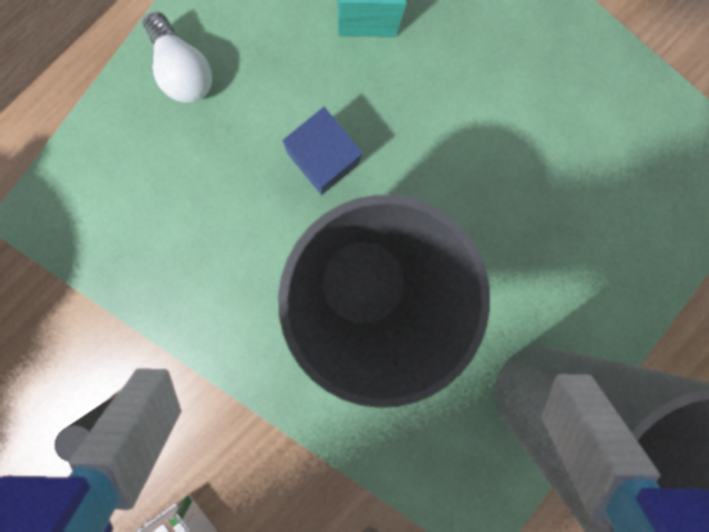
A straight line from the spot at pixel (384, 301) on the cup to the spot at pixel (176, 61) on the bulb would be 14.6 cm long.
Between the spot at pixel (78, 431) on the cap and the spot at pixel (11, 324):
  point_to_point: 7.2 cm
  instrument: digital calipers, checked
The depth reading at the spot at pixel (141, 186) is 19.5 cm.
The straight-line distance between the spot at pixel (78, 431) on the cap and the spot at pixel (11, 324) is 7.2 cm.
